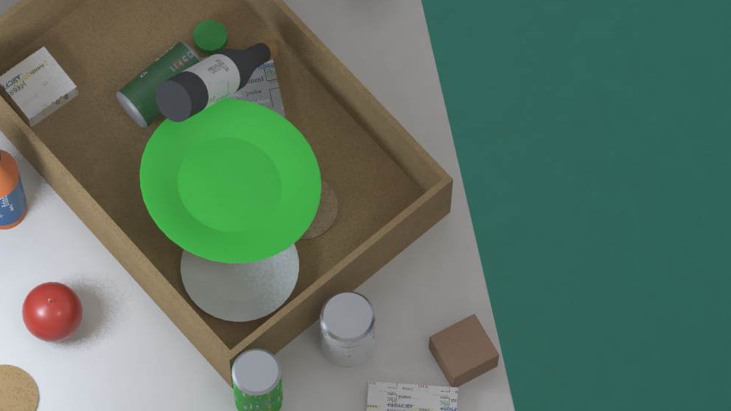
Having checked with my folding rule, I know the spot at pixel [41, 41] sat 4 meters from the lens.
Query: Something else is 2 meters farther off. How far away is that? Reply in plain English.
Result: Going by the figure you gave, it's 6 meters.
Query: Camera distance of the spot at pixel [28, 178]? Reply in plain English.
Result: The scene depth at the spot at pixel [28, 178] is 3.93 meters.
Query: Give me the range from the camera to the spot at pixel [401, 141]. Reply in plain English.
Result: The camera sees the spot at pixel [401, 141] at a depth of 3.85 meters.
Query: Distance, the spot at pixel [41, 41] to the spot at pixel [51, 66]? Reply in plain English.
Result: In the real scene, the spot at pixel [41, 41] and the spot at pixel [51, 66] are separated by 0.06 meters, point to point.
